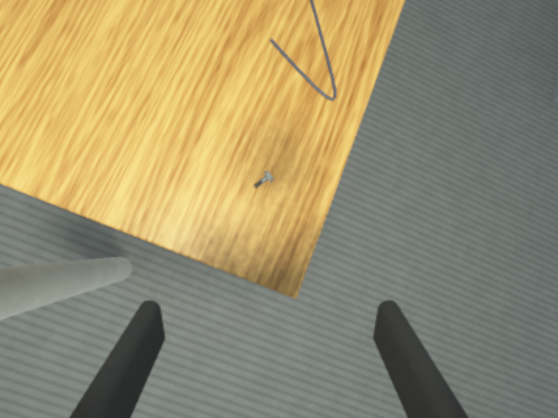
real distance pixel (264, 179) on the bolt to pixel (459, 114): 154 cm
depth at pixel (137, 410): 106 cm
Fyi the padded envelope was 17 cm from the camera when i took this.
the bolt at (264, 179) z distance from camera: 34 cm
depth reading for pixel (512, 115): 157 cm
